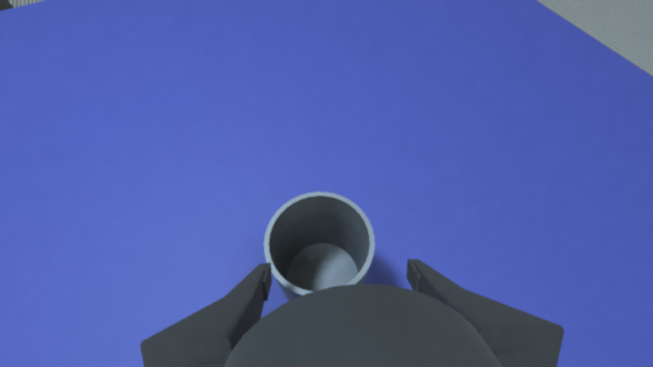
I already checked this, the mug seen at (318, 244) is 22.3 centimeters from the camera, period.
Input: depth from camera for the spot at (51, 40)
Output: about 35.3 centimeters
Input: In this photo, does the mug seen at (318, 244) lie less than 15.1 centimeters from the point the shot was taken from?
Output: no
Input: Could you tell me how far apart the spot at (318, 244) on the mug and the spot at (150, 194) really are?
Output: about 14 centimeters
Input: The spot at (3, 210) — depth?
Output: about 24.3 centimeters
